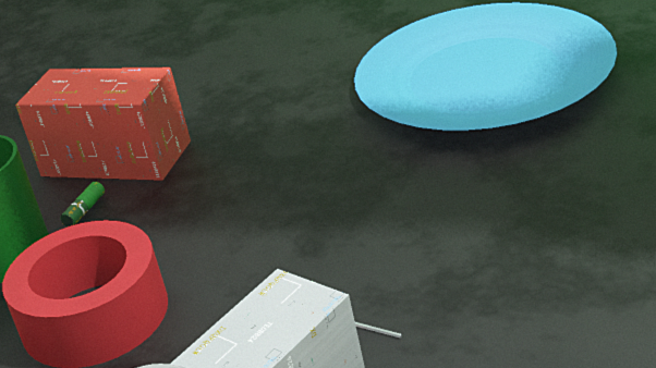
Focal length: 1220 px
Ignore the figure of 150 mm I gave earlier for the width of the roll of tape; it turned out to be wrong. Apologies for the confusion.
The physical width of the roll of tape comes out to 112 mm.
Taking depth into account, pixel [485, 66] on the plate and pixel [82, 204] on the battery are 386 mm apart.
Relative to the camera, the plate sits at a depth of 1110 mm.
